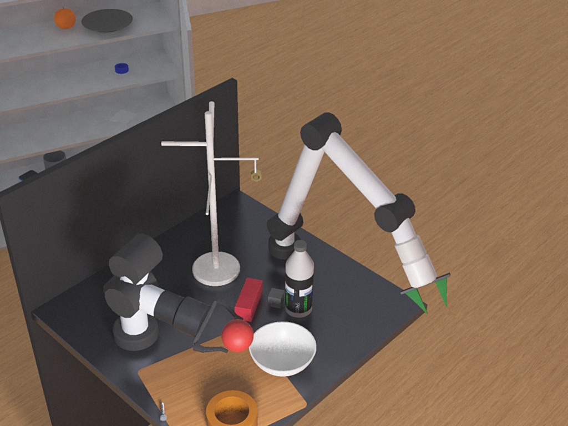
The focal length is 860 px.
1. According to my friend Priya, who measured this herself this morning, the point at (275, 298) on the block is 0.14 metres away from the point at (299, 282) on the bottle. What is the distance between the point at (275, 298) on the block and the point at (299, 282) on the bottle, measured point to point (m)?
0.14
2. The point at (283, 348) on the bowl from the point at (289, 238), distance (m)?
0.44
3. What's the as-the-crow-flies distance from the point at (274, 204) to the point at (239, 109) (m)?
1
